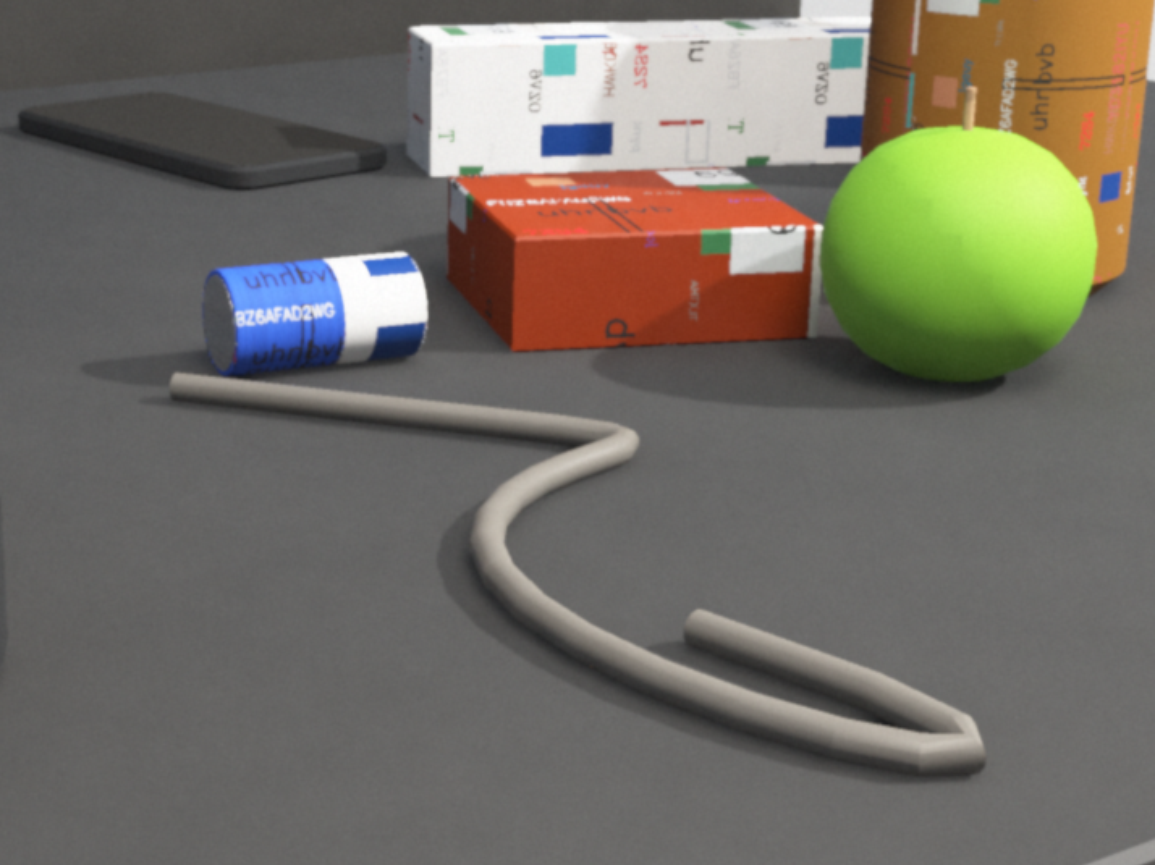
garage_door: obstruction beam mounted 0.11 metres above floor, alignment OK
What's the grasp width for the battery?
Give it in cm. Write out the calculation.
Distance ~ 59.8 cm
Edges: (308, 261), (320, 364)
Apparent size = sqrt((320 - 308)**2 + (364 - 261)**2) = 104 px
Focal length ~ 2460 px
Real size = distance * apparent size / focal length = 59.8 * 104 / 2460 = 2.5 cm
